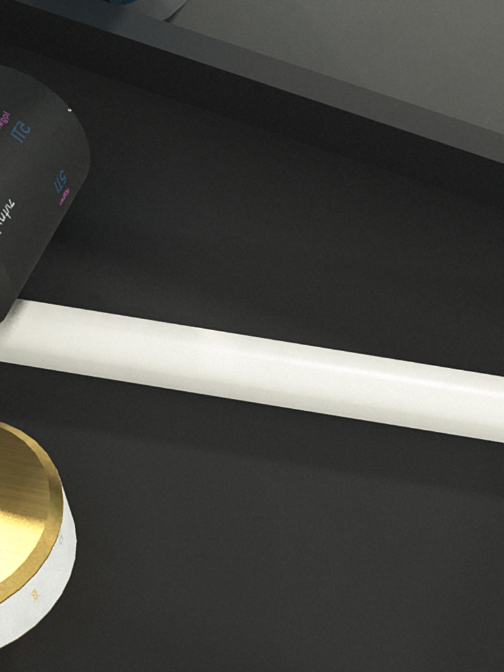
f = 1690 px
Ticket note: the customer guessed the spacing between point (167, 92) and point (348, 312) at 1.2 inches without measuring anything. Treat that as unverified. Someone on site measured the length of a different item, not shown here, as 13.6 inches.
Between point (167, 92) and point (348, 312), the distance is 4.4 inches.
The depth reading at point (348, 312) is 26.2 inches.
